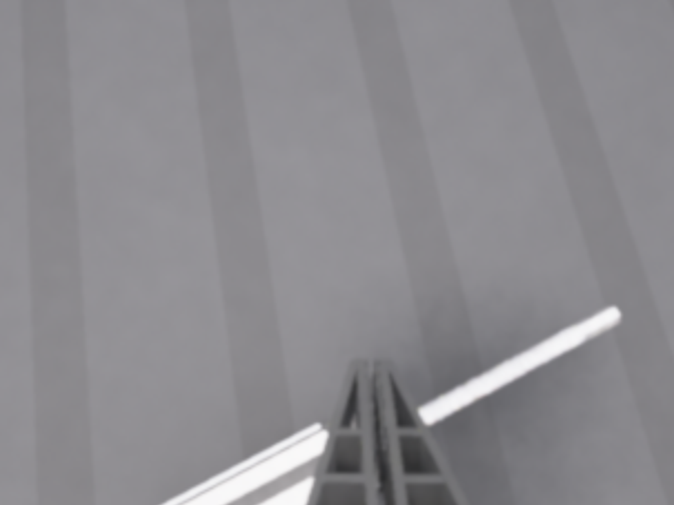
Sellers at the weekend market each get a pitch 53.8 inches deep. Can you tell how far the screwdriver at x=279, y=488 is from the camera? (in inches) 6.3 inches.
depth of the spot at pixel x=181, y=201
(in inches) 7.8 inches.
